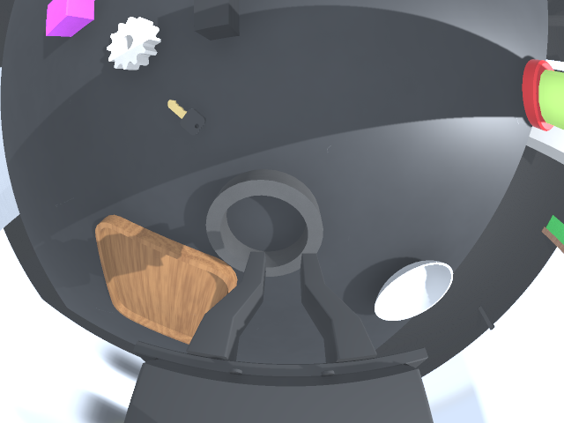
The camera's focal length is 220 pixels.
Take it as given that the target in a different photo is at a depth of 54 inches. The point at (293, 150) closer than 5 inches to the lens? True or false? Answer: False.
